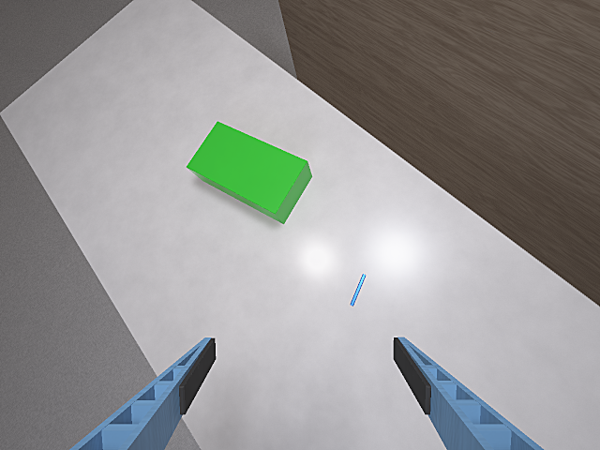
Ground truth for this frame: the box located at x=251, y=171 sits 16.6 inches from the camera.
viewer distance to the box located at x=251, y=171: 16.6 inches
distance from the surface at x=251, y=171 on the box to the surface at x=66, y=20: 103.5 inches
